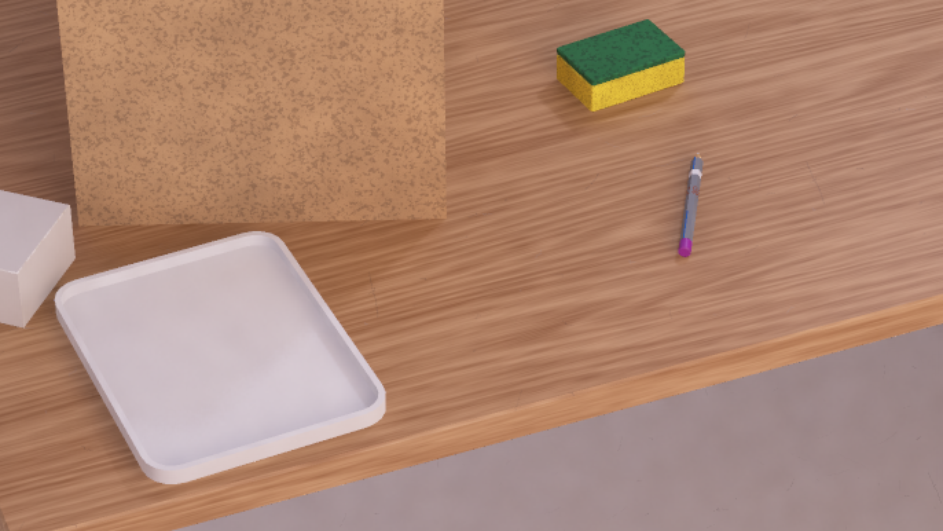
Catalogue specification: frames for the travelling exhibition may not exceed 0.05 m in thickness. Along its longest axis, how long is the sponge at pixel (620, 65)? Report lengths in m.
0.1

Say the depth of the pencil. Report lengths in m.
2.34

